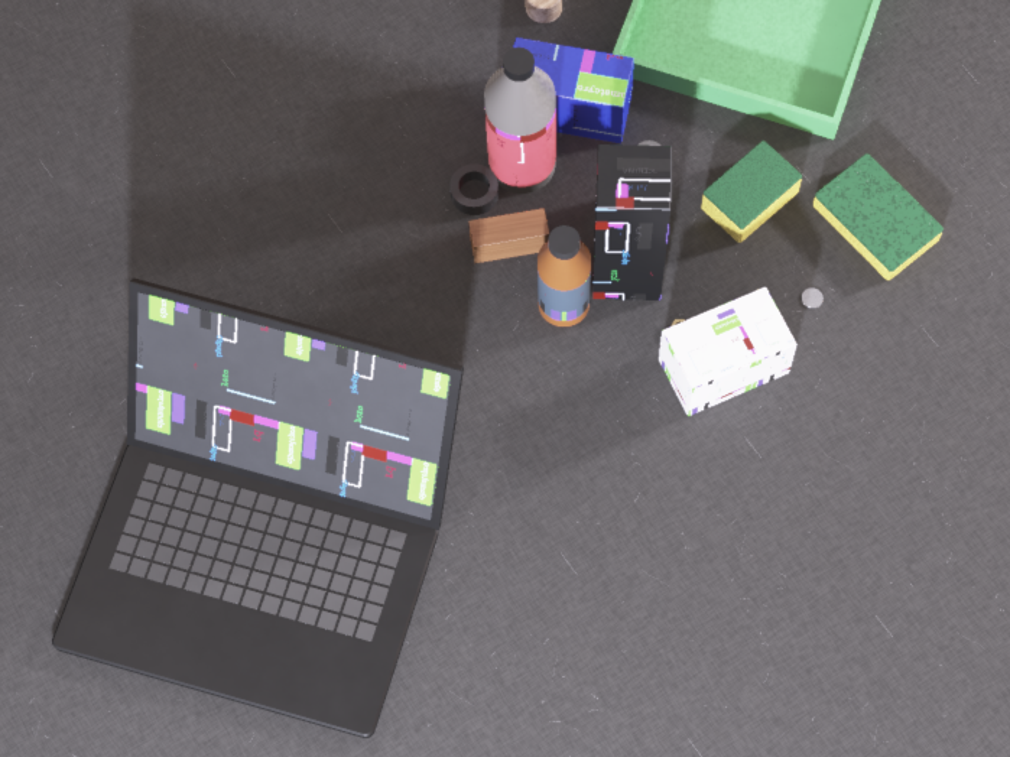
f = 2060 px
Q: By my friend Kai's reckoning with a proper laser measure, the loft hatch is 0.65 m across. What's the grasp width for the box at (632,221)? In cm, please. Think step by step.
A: Distance from the camera: about 192.5 cm
Edges: (596, 221), (668, 223)
Apparent size = sqrt((668 - 596)^2 + (223 - 221)^2) = 72 px
Physical size = distance from the camera * apparent size / focal length = 192.5 * 72 / 2060 = 6.7 cm
